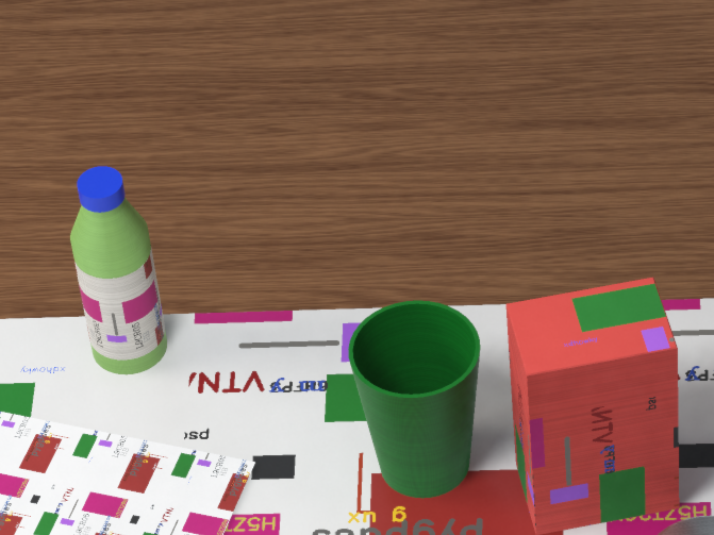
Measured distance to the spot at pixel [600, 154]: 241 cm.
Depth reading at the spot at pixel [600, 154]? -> 241 cm.
